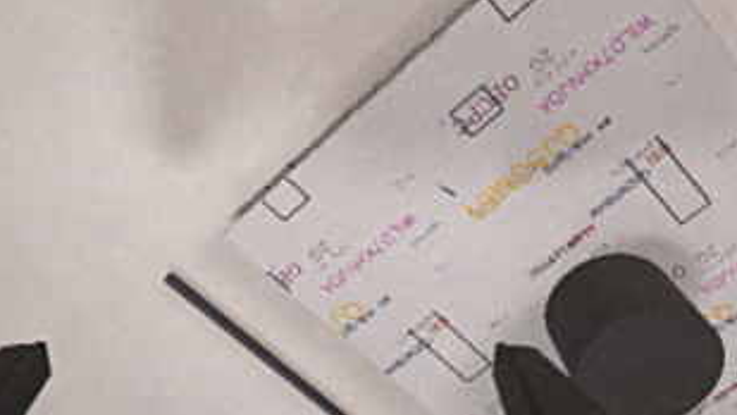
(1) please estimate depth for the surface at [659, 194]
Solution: It's roughly 16 centimeters from the lens.
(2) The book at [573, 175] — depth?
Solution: Its depth is about 15.6 centimeters.
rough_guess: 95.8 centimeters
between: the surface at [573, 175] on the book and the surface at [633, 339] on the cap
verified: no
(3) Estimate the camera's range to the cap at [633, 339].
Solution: About 14.9 centimeters from the camera.
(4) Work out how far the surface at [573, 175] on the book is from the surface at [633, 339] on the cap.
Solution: 4.1 centimeters or so.
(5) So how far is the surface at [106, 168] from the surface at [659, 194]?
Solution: My estimate is 14.4 centimeters.
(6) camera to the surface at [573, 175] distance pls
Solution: The depth is 15.6 centimeters.
